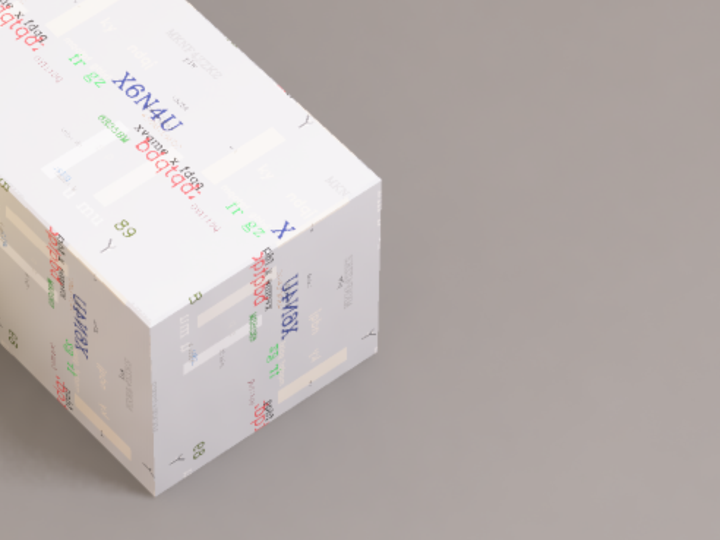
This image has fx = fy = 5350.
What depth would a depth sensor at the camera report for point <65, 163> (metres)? Roughly 1.32 meters
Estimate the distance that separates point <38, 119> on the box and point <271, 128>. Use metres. Roughly 0.06 meters
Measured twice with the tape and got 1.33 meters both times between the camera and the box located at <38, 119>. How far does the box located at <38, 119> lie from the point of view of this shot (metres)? 1.33 meters
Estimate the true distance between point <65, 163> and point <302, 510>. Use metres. Roughly 0.11 meters
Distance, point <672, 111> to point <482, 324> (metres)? Roughly 0.09 meters
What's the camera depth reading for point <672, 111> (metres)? Roughly 1.43 meters
